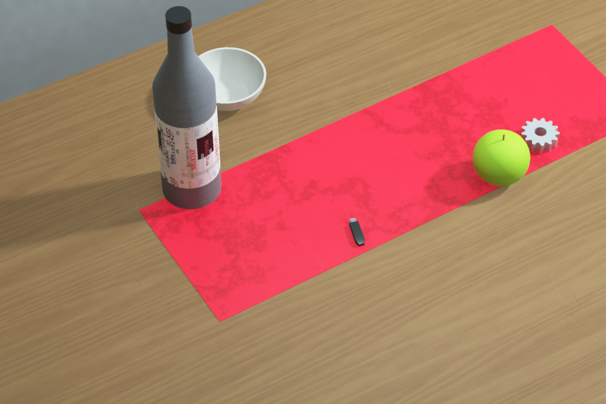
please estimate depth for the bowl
243 cm
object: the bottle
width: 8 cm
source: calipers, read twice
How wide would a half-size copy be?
4 cm
